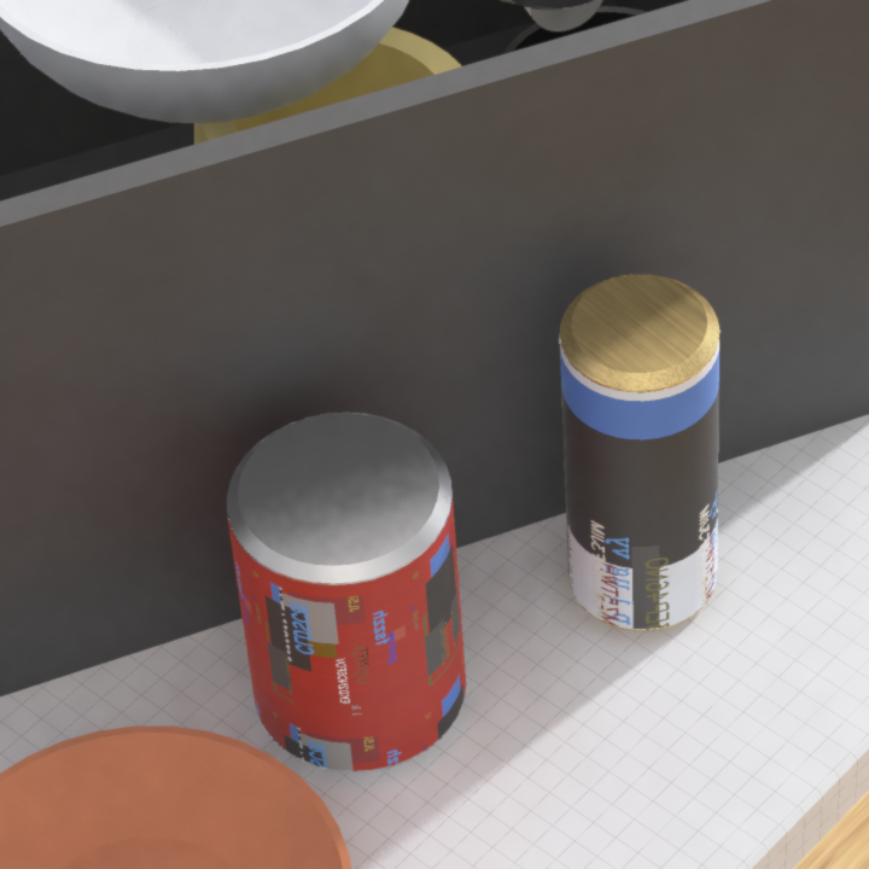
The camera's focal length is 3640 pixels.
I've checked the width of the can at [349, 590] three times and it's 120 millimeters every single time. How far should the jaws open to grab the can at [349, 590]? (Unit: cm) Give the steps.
Real size ≈ 12.0 cm (from the question)
No estimate is needed, so the answer is 12.0 cm.
